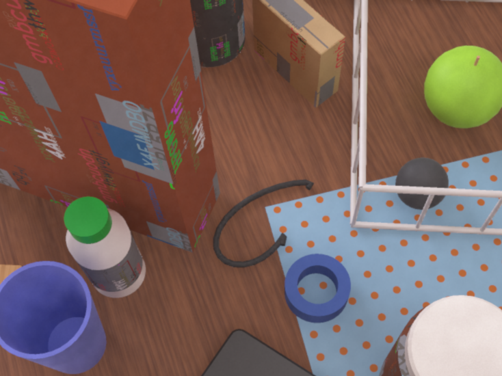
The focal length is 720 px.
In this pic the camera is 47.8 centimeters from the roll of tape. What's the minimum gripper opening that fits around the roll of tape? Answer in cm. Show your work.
Depth = 47.8 cm (as stated)
Opposite edges: (284, 288), (350, 288)
Span in pixels = 350 - 284 = 66 px
Actual span = depth × span in pixels / focal length = 47.8 × 66 / 720 = 4.4 cm
